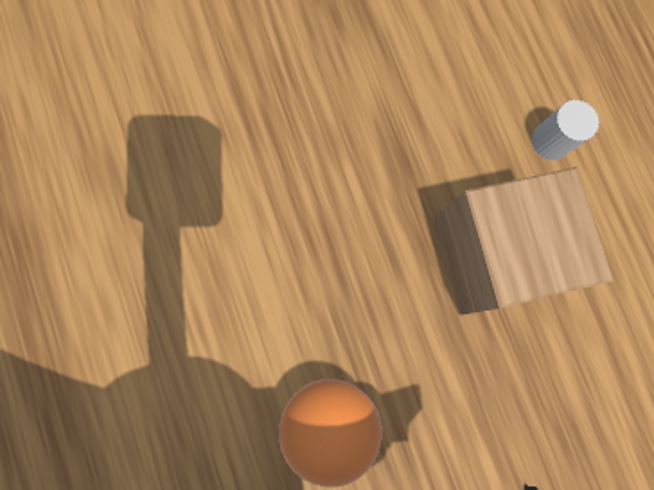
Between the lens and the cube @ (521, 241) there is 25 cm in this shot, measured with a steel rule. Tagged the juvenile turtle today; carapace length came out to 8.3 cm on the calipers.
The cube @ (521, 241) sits 25 cm from the camera.
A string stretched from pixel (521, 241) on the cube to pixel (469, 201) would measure 3.2 cm.
